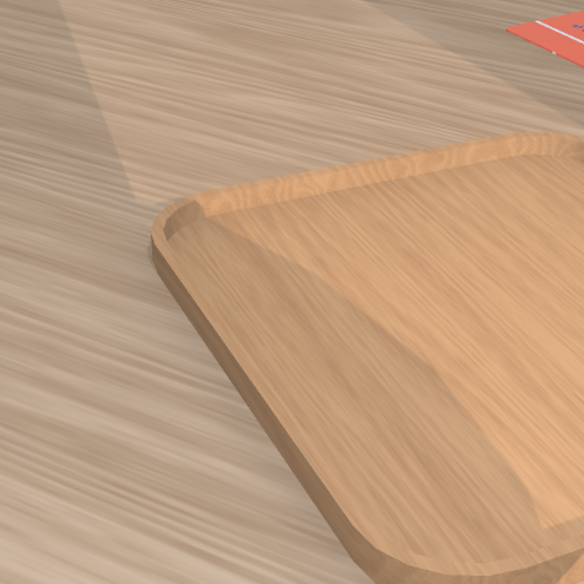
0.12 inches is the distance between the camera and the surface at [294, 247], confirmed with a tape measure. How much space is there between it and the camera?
It looks closer to 15.8 inches, so I'd double-check that 0.12 inches.

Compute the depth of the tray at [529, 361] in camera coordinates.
13.5 inches

